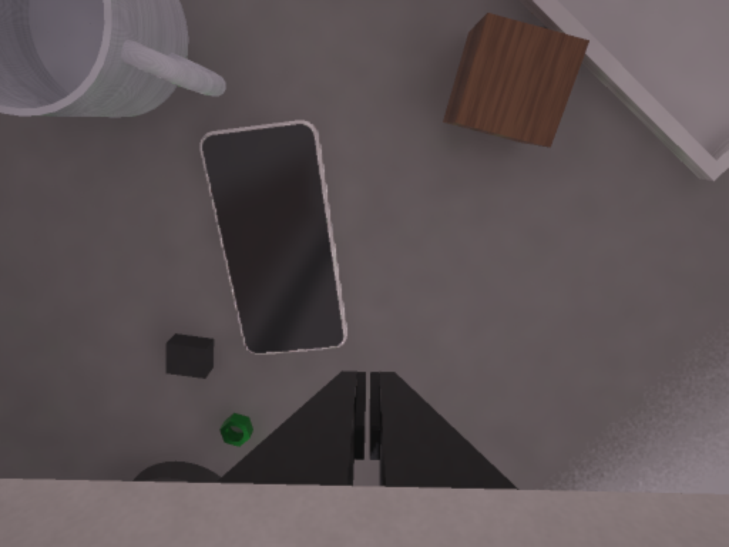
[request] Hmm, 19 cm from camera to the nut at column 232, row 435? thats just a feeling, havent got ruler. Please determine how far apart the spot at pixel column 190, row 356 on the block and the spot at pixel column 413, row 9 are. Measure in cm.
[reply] 24.7
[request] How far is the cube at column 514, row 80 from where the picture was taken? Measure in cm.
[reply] 21
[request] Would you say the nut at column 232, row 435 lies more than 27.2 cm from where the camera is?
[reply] yes
